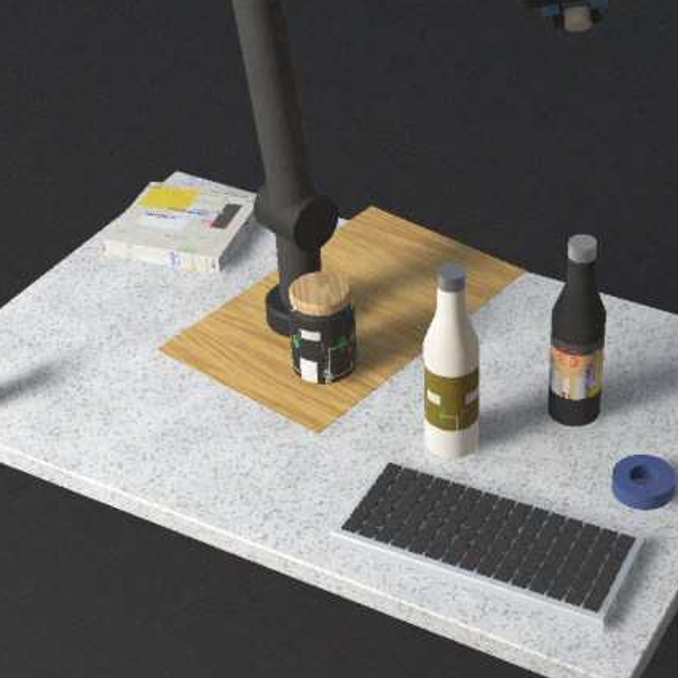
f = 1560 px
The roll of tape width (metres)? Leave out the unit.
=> 0.07
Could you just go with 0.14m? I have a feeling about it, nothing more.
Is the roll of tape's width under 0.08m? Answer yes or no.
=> Yes.
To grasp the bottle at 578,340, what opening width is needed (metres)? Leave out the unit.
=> 0.06
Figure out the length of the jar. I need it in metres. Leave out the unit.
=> 0.13
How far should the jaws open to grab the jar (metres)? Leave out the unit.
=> 0.07
